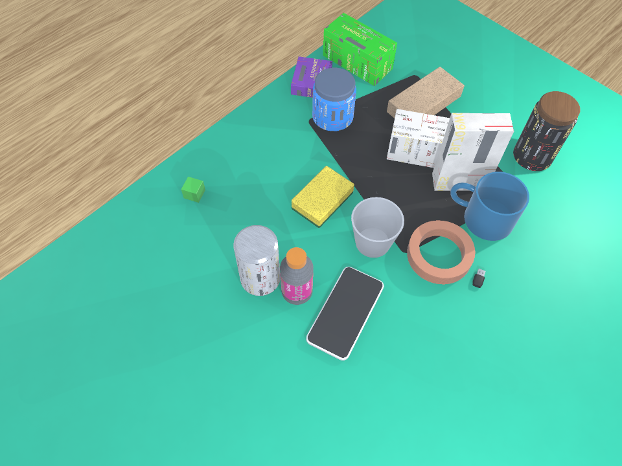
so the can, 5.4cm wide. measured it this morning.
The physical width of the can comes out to 5.4cm.
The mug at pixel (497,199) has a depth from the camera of 91.6cm.
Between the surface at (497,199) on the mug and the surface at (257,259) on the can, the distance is 40cm.
